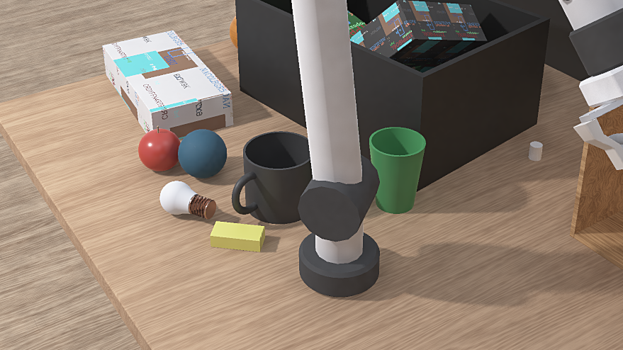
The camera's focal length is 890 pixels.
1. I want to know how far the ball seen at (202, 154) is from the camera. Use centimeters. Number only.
117.9
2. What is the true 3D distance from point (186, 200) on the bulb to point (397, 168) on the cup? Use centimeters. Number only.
26.6
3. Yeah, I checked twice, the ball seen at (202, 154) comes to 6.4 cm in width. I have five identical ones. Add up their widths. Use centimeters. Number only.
32
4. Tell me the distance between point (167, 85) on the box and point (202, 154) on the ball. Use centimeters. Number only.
19.7
